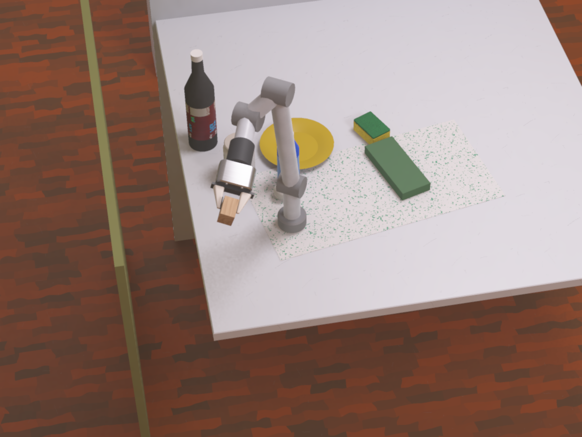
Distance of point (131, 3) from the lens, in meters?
5.52 metres.

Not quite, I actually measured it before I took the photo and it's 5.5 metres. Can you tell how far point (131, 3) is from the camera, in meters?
5.5 metres.

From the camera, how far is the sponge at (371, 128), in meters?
3.56 metres.

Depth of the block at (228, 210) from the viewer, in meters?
2.88 metres.

